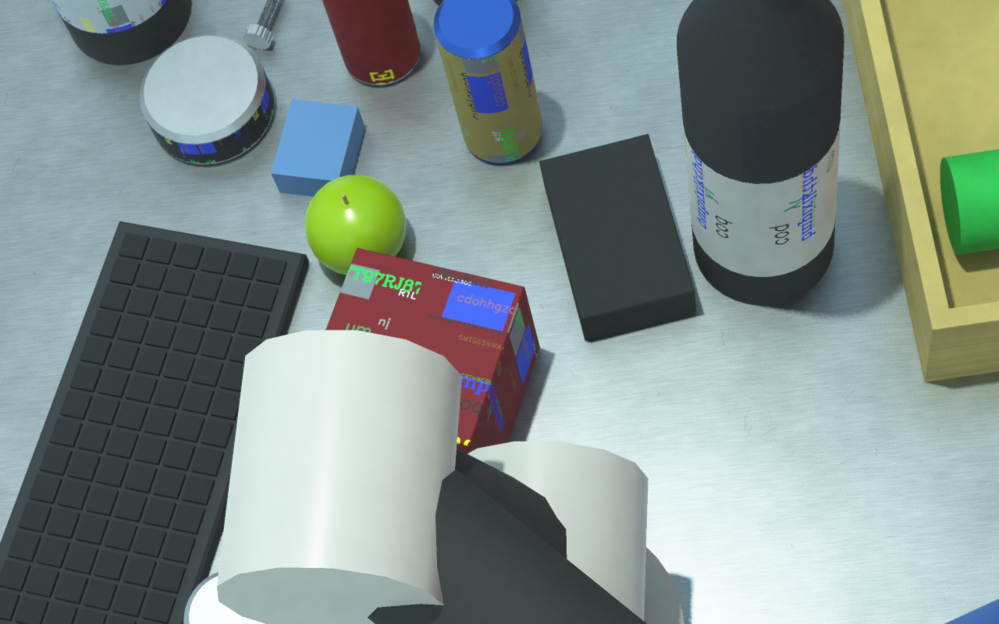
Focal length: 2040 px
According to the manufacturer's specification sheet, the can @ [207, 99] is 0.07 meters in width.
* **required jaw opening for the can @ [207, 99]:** 0.07 meters
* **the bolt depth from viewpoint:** 1.16 meters
